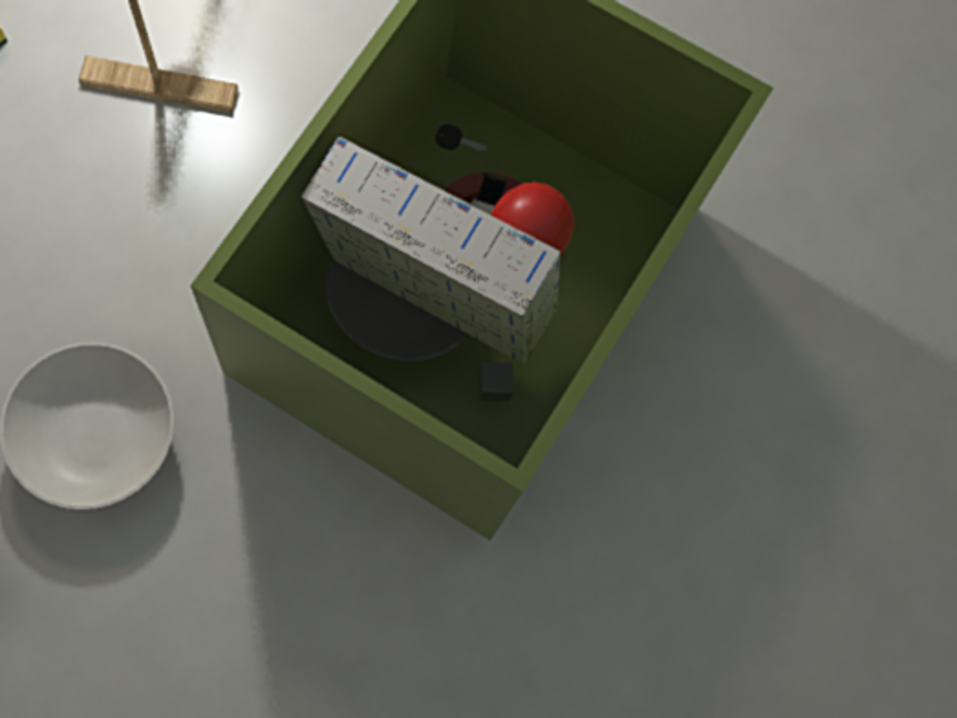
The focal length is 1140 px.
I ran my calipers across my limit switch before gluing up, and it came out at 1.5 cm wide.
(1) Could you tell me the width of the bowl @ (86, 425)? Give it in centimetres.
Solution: 15.6 cm
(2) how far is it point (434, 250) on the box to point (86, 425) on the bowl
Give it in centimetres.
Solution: 39.1 cm
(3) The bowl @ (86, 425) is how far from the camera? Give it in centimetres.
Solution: 107.7 cm
